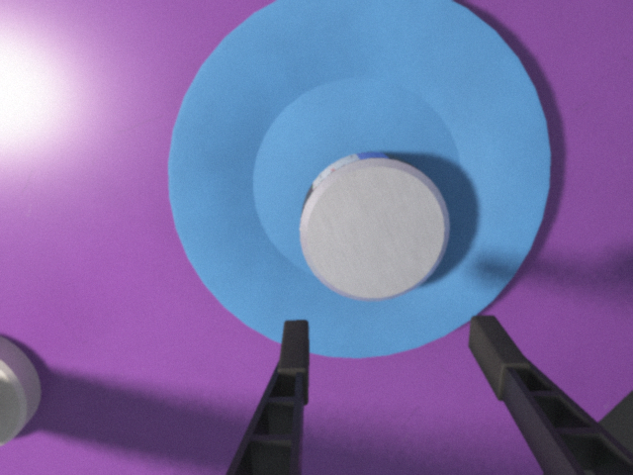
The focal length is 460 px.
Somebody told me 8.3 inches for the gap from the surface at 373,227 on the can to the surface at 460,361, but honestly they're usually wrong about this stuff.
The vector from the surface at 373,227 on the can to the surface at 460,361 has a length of 5.4 inches.
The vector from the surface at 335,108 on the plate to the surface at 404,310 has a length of 5.3 inches.
